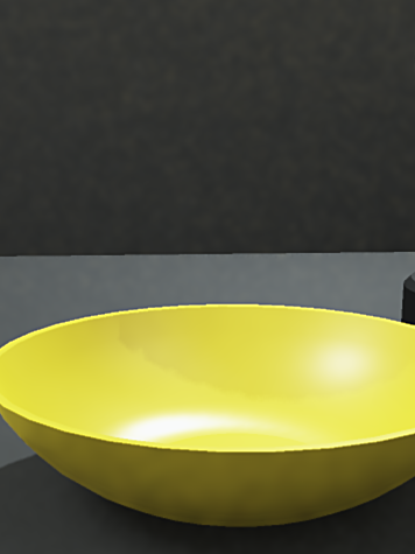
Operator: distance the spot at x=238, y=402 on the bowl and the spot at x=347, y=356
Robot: Roughly 5 centimetres.
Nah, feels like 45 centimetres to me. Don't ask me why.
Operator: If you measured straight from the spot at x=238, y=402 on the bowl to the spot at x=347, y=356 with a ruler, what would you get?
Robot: About 5 centimetres.
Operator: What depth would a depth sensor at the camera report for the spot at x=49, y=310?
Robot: It's 61.7 centimetres away.
